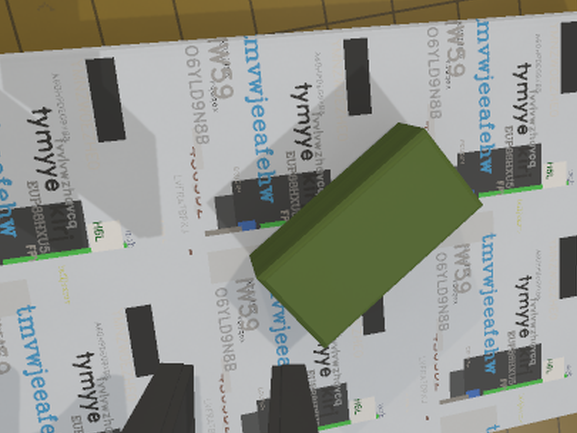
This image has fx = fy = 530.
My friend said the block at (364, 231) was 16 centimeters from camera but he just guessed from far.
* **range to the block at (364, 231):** 13 centimeters
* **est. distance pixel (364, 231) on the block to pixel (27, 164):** 8 centimeters
